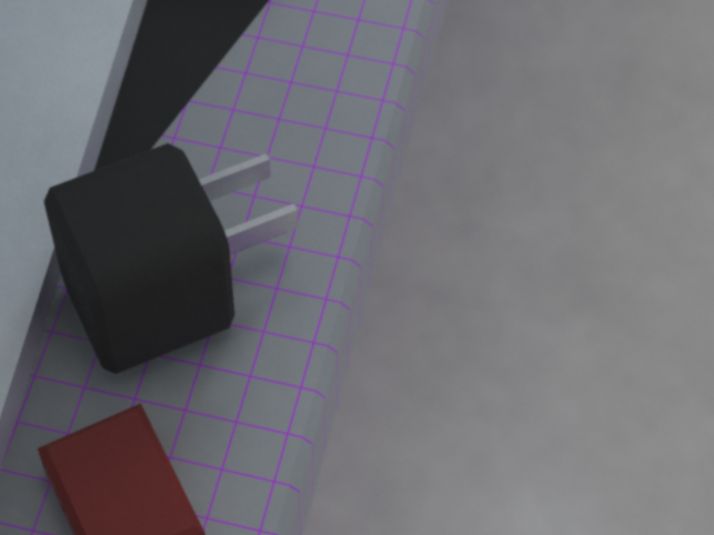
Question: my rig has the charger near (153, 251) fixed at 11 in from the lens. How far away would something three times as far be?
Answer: 33 in.

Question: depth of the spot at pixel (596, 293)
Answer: ~47.5 in.

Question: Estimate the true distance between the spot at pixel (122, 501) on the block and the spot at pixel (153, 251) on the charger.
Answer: ~1.6 in.

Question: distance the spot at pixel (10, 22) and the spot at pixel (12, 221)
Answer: ~1.8 in.

